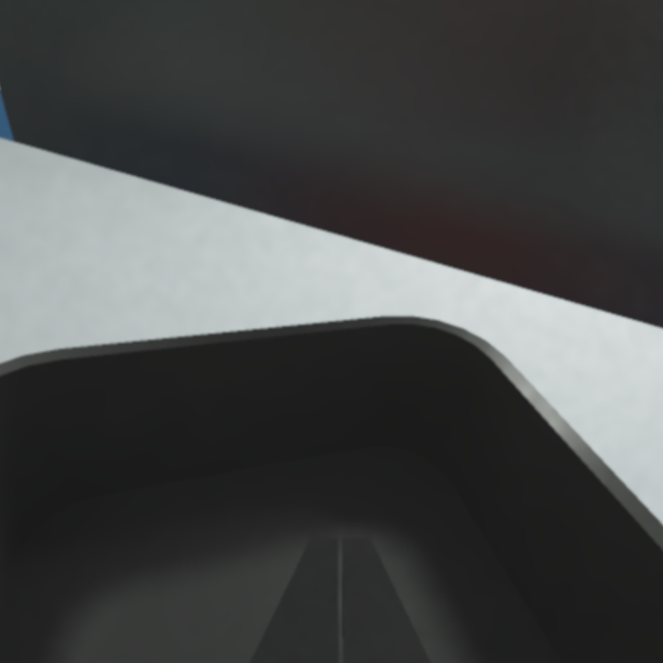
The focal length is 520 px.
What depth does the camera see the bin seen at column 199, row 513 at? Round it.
23 cm.
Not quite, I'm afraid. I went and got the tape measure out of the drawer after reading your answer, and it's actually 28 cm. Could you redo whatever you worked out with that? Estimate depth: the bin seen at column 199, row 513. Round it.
28 cm.
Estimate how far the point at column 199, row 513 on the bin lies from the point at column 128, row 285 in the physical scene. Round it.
27 cm.
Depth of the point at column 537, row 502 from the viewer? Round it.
23 cm.
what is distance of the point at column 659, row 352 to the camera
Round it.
46 cm.
